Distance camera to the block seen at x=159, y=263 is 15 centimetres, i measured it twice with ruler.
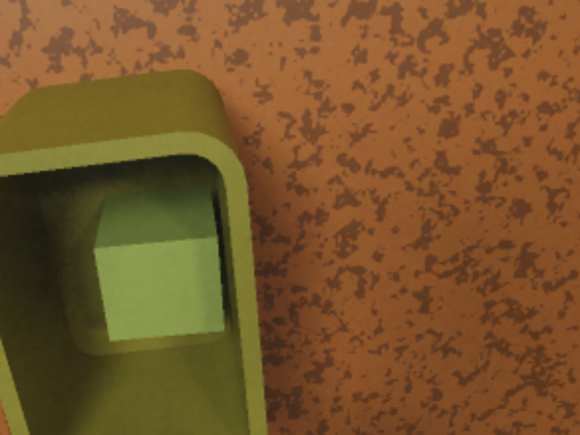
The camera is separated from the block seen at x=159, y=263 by 15 centimetres.
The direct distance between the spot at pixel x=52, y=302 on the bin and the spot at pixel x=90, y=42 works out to 6.6 centimetres.
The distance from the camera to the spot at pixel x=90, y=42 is 16.7 centimetres.
